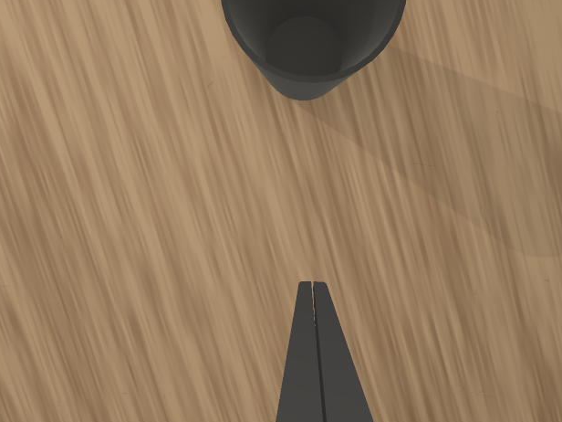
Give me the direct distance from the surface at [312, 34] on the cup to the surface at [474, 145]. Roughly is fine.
0.14 metres.

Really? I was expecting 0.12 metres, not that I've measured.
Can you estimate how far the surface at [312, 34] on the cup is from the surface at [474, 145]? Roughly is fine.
0.14 metres.

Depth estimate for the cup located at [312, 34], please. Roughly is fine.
0.24 metres.

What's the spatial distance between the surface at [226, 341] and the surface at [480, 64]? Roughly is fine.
0.28 metres.

